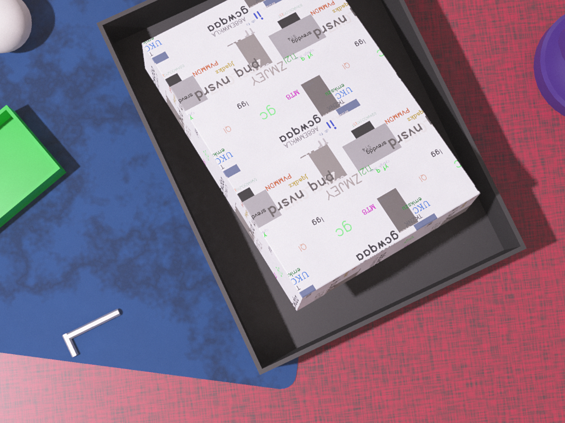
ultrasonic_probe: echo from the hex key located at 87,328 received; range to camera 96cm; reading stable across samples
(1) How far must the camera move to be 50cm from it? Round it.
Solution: 46cm
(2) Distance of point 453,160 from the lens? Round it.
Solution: About 87cm
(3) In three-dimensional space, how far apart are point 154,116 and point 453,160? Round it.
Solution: About 31cm
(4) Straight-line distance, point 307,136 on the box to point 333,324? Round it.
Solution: About 21cm
